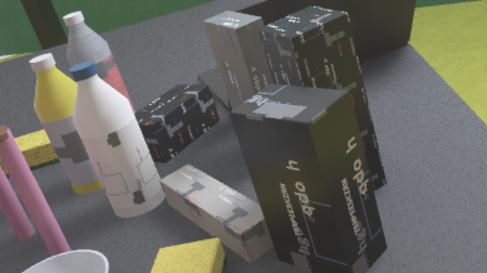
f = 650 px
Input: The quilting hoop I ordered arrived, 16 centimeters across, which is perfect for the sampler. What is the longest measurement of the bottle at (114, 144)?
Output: Roughly 20 centimeters at its longest.
